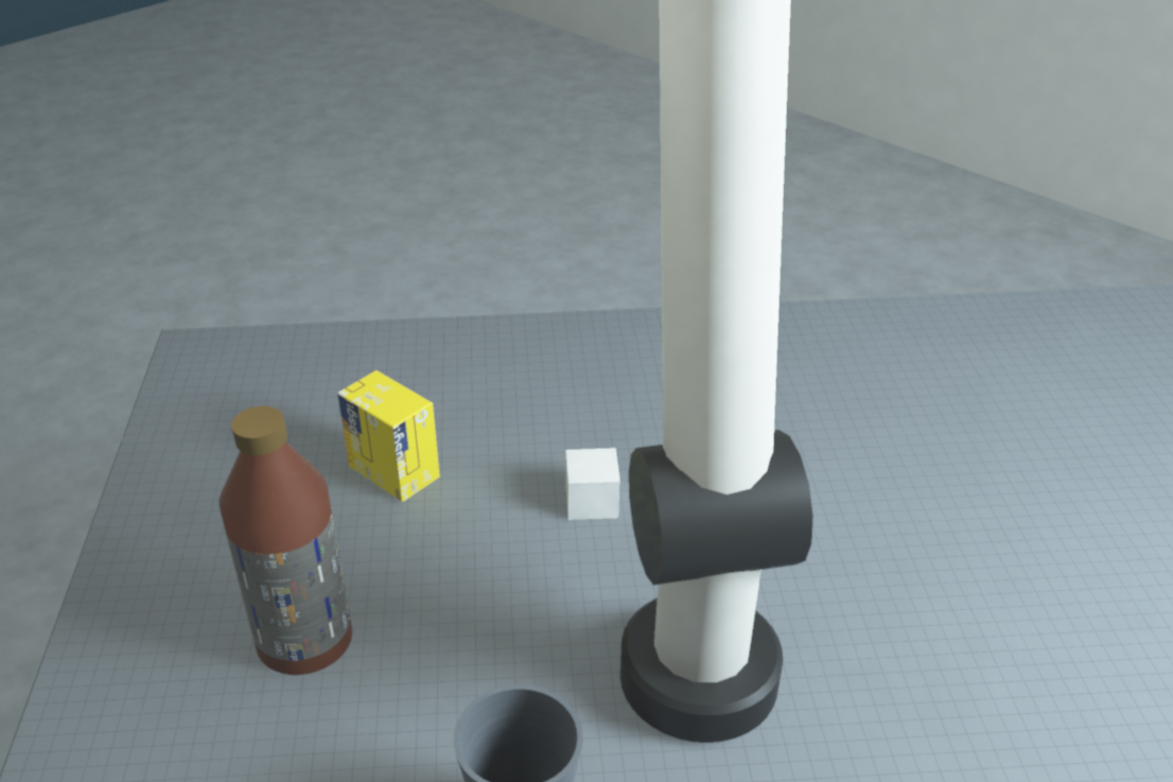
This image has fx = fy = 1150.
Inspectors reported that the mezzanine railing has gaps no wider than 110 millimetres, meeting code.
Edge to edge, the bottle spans 63 millimetres.
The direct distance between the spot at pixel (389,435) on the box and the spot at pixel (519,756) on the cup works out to 277 millimetres.
